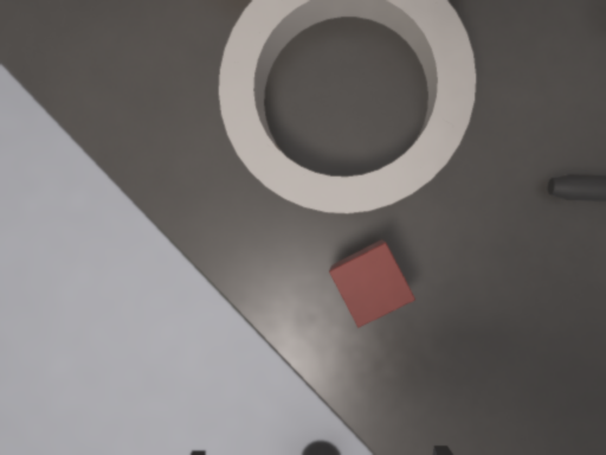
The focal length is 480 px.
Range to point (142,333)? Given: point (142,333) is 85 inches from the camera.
85 inches
